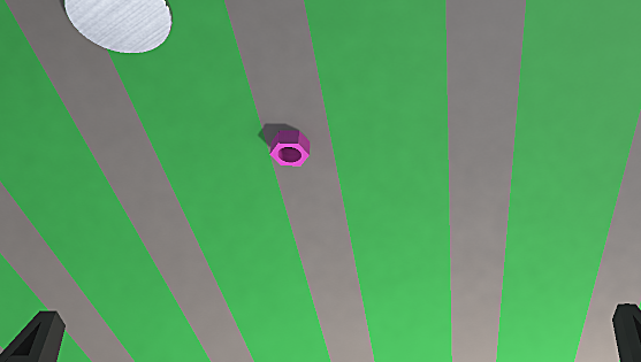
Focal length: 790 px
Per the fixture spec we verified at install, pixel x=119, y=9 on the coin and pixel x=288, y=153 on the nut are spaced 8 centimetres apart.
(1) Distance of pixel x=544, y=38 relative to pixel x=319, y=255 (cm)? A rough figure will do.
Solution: It comes to 15 centimetres.
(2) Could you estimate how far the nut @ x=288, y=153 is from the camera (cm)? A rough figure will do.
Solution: That's 29 centimetres.
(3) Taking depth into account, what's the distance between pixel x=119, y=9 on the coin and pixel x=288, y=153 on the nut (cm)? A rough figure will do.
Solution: According to the information above, 8 centimetres.
